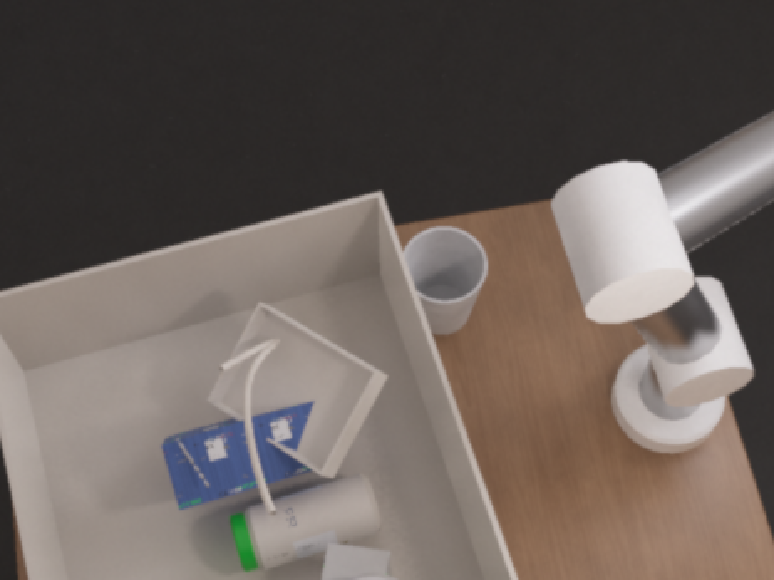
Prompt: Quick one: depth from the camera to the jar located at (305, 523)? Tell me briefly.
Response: 4.3 feet from the camera.

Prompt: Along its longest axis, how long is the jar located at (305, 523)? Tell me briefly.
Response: close to 0.5 feet

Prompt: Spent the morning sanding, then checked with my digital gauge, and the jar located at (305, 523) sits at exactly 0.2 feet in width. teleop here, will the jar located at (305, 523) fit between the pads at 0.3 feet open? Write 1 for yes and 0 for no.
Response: 1

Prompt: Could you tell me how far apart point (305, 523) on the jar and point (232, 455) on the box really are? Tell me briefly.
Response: It comes to 0.3 feet.

